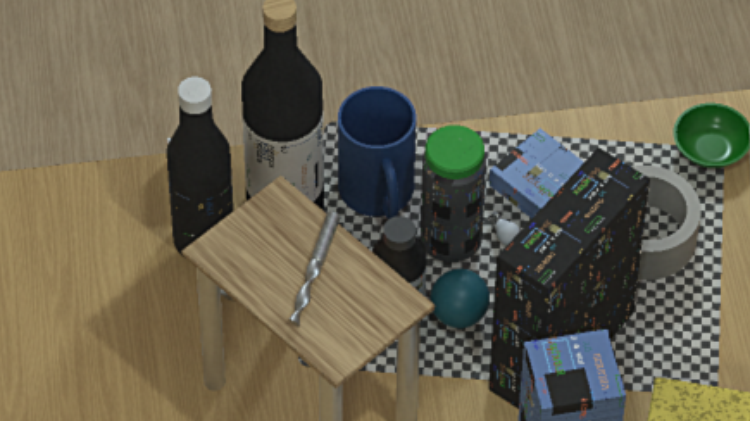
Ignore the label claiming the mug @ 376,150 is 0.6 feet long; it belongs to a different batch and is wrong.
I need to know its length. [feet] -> around 0.4 feet
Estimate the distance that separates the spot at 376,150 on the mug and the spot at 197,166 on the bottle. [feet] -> Approximately 0.6 feet.
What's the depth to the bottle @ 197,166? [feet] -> 9.9 feet.
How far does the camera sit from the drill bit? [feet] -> That's 9.4 feet.
